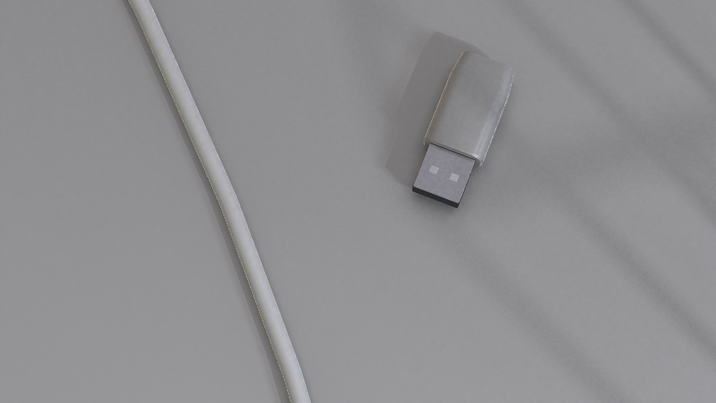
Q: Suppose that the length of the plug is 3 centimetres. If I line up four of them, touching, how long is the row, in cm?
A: 12 centimetres
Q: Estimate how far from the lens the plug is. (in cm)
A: Roughly 26.8 centimetres
